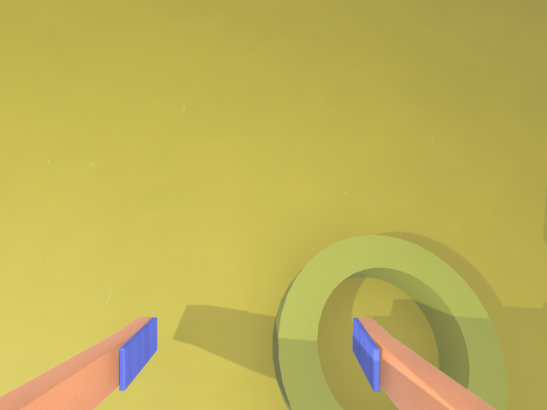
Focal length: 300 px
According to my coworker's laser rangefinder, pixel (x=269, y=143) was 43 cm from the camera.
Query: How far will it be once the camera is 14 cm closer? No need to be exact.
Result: 29 cm
